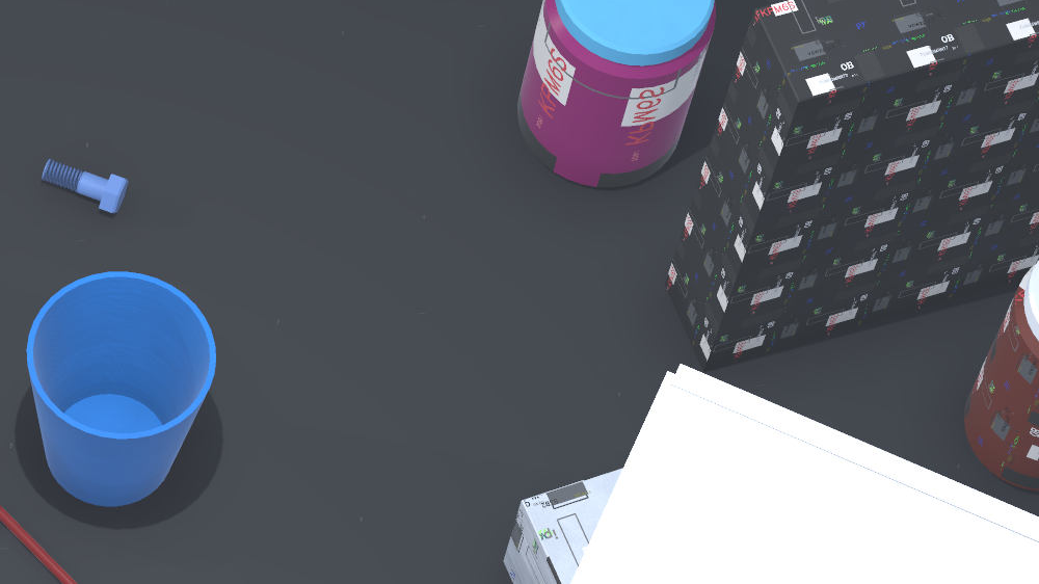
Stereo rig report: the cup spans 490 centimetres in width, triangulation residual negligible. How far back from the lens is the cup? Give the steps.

490 centimetres can't be right, so I'll go by the picture.
Real size ≈ 8.8 cm
Endpoints: (35, 404), (214, 368)
Apparent size = √((214 - 35)² + (404 - 368)²) = 183 px
Focal length ≈ 4870 px
Depth = focal length · real size / apparent size = 4870 · 8.8 / 183 = 234.2 cm
